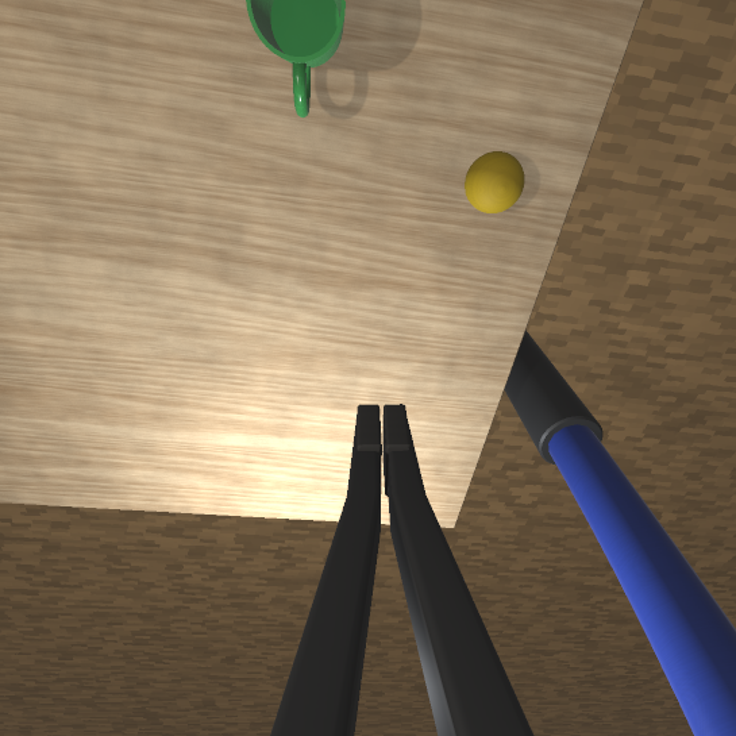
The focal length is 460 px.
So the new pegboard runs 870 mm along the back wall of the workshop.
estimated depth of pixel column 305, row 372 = 586 mm
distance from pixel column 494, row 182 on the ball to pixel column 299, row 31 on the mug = 216 mm
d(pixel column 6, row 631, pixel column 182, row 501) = 2227 mm
